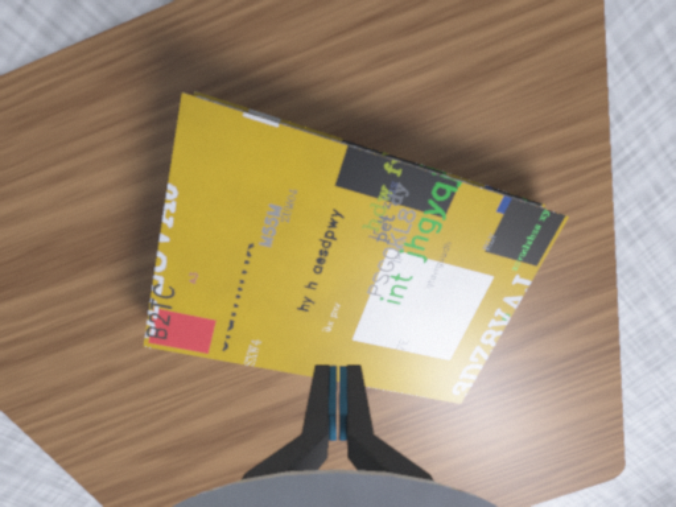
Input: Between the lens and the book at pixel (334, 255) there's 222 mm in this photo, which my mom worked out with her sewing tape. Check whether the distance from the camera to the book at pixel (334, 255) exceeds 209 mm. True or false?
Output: true
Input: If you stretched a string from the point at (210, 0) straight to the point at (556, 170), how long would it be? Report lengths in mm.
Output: 217
